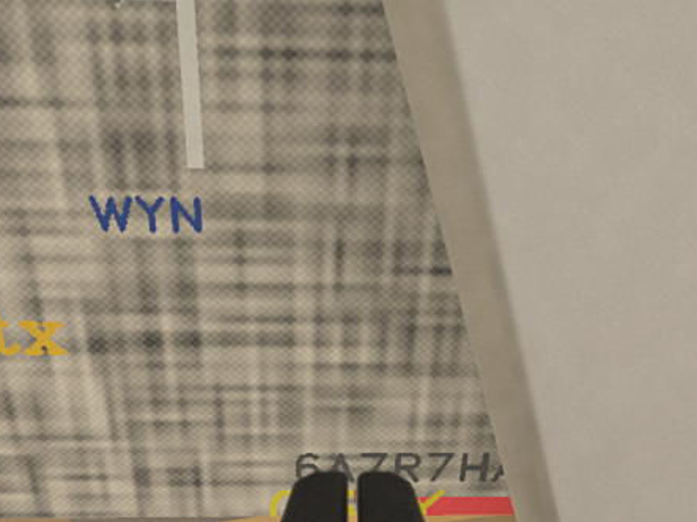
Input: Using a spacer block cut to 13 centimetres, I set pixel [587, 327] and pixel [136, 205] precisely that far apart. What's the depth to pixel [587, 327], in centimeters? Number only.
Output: 6
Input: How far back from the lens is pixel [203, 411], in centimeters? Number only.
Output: 20
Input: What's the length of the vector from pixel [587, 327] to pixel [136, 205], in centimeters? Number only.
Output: 13
